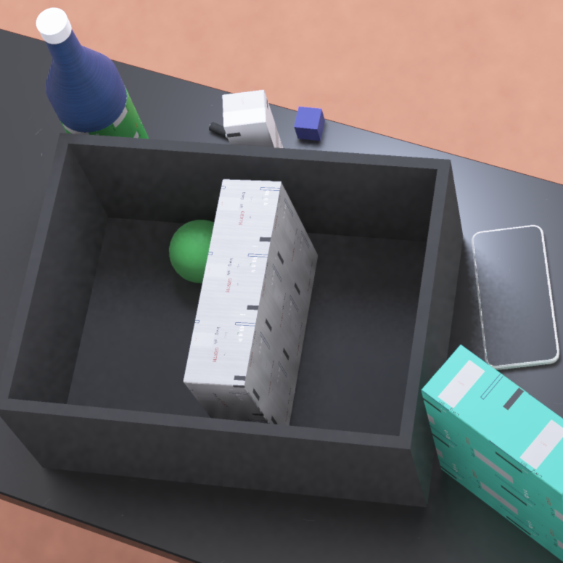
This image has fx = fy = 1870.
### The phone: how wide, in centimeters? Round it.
7 cm

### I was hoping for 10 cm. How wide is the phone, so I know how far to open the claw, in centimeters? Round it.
7 cm

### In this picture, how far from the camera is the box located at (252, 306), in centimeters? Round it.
178 cm

